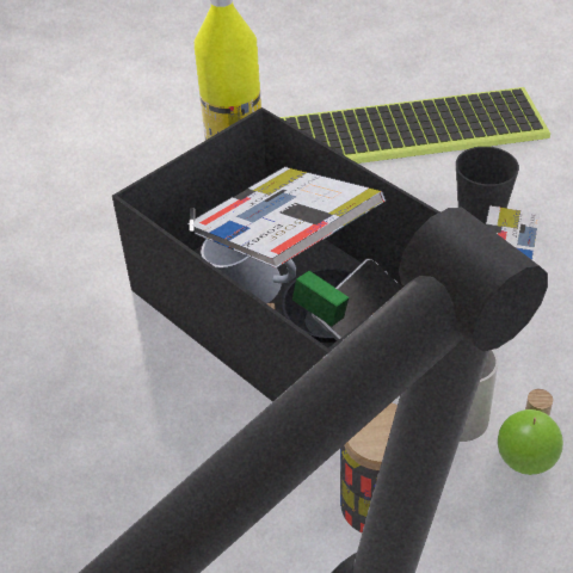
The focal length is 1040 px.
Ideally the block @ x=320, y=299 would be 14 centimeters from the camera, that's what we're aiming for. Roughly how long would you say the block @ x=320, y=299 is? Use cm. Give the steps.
Depth ≈ 123.2 cm
Edge pixels: (296, 282), (344, 315)
Span in the image = sqrt((344 - 296)^2 + (315 - 282)^2) = 58 px
Real span = depth * span in the image / focal length = 123.2 * 58 / 1040 = 6.9 cm
